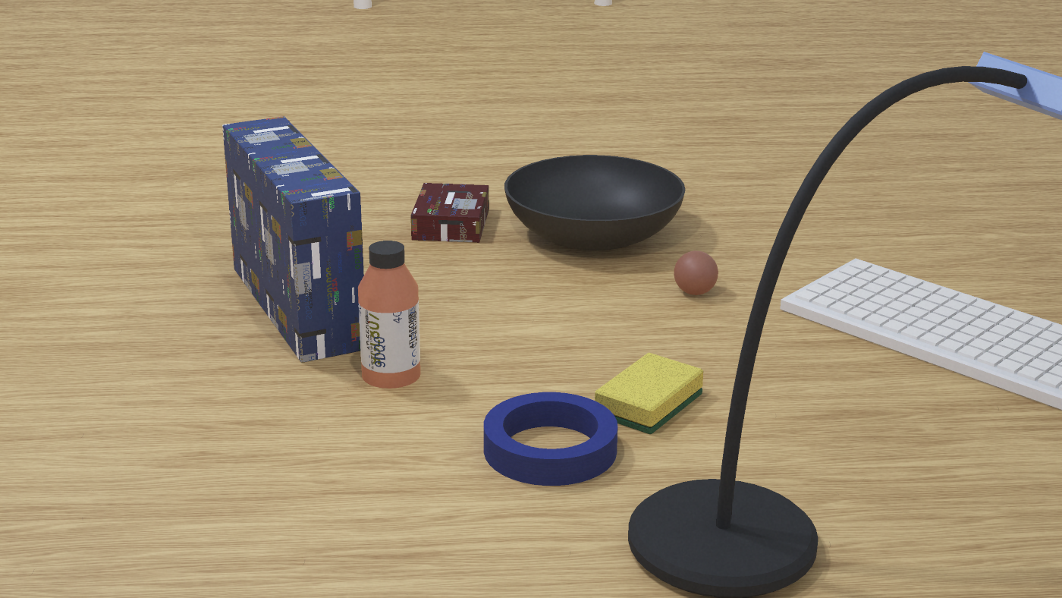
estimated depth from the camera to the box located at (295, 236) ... 1.36 metres
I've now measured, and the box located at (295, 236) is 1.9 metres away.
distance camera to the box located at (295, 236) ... 1.9 metres
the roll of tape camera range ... 1.7 metres
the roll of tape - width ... 0.15 metres
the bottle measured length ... 0.18 metres
